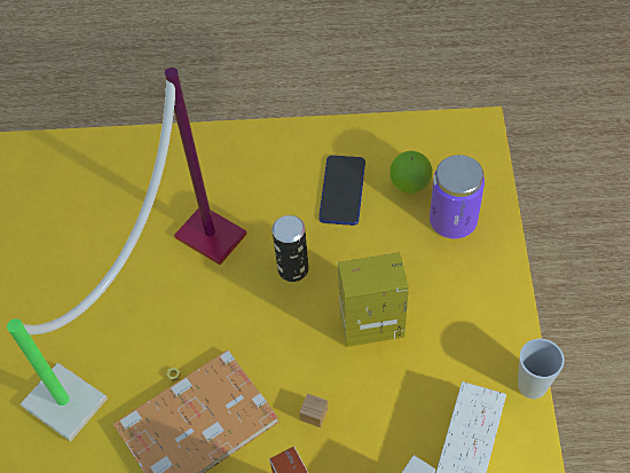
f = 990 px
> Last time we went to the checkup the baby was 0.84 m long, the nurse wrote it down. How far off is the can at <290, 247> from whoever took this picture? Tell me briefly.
Seen from the camera, the can at <290, 247> lies at a depth of 1.58 m.
